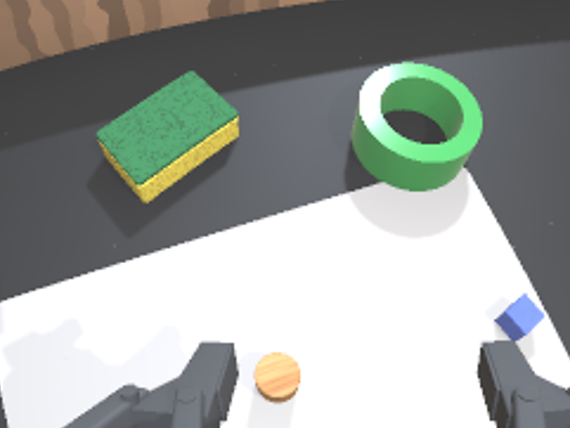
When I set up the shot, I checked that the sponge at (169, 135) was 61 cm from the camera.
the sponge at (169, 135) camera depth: 61 cm
